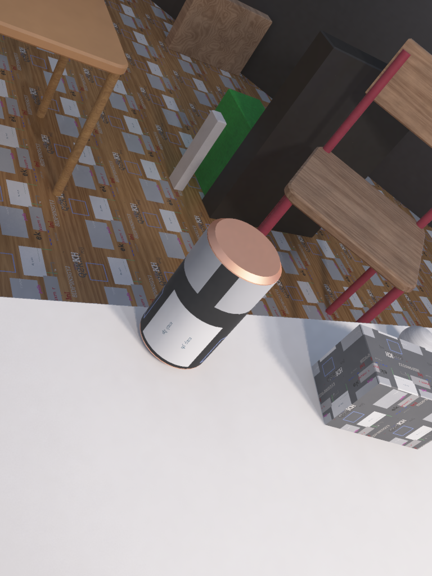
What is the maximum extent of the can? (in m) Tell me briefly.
Somewhere around 0.133 meters.
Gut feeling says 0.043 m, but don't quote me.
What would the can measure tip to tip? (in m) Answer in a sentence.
It's 0.133 meters long.
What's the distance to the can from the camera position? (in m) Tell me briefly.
Looks like 0.425 meters.
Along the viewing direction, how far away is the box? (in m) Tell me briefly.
Roughly 0.499 meters.
